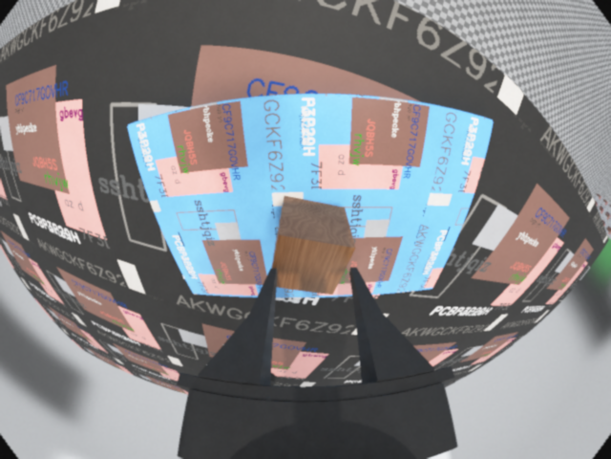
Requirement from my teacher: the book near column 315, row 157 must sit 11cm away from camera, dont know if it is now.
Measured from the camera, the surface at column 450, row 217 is 15.5cm away.
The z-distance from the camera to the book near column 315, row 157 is 13cm.
